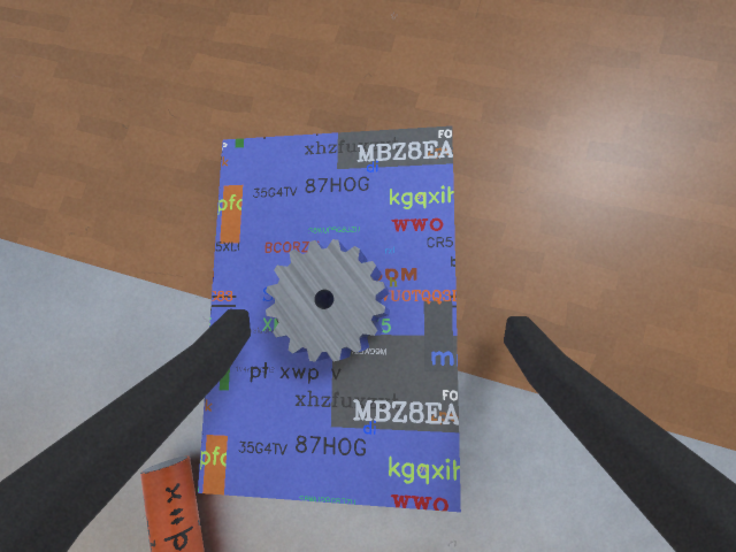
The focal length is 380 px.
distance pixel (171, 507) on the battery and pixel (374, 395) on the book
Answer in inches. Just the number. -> 4
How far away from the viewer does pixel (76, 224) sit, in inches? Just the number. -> 8.6
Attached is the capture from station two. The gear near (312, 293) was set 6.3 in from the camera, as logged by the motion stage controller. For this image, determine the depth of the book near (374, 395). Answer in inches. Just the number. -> 6.8
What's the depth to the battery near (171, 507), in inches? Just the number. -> 6.7
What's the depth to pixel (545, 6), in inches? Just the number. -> 7.8
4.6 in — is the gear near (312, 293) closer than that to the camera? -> no
